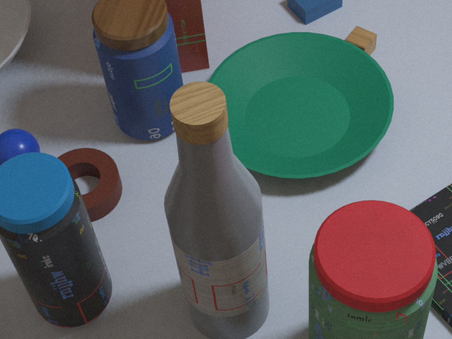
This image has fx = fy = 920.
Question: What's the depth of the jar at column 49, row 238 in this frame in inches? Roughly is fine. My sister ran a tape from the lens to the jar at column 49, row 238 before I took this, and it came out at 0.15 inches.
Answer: That 0.15 inches doesn't fit this picture. I'd estimate 23 inches.

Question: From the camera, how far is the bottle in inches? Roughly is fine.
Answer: 21 inches

